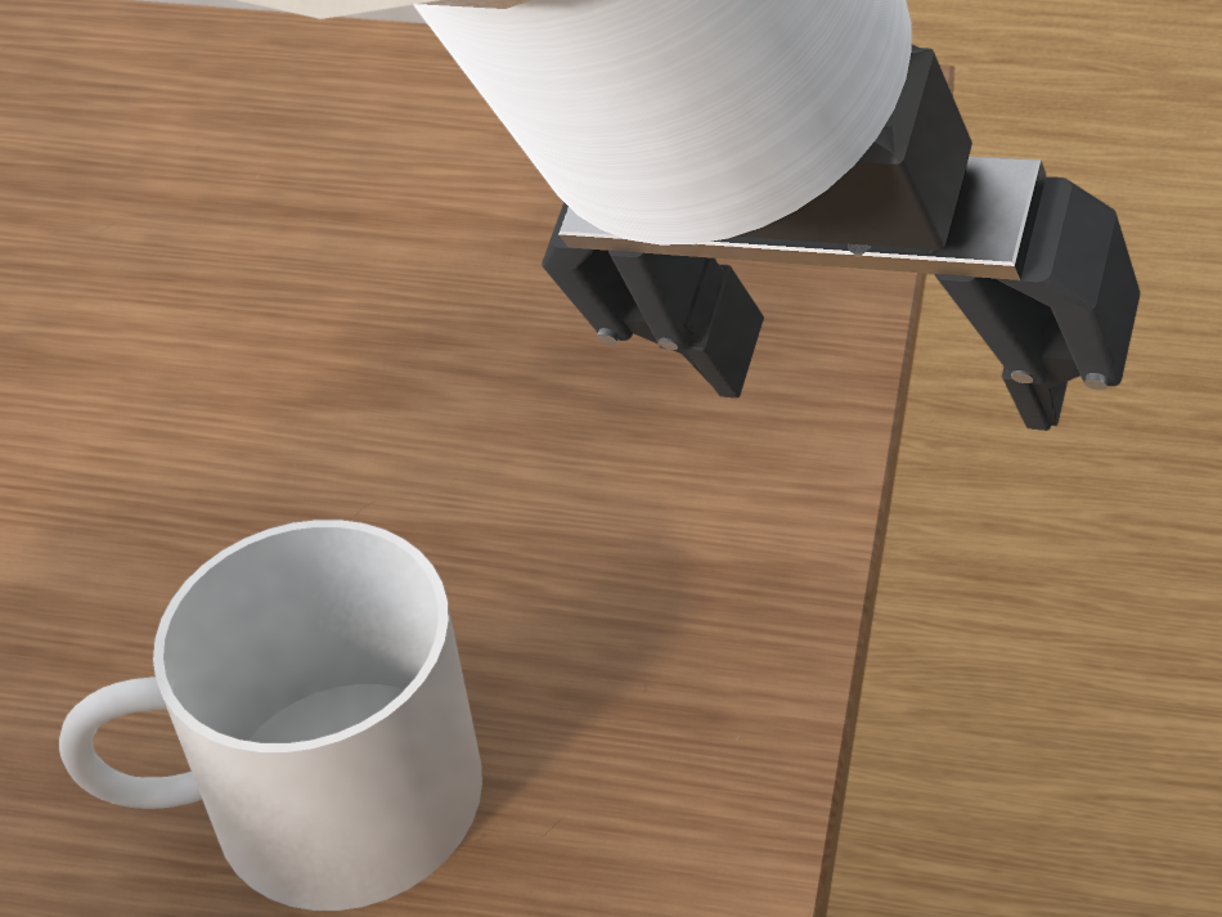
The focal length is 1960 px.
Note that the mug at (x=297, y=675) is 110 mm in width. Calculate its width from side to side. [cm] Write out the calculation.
Physical size = 11.0 cm (from the question)
There's nothing to calculate: the width is 11.0 cm.
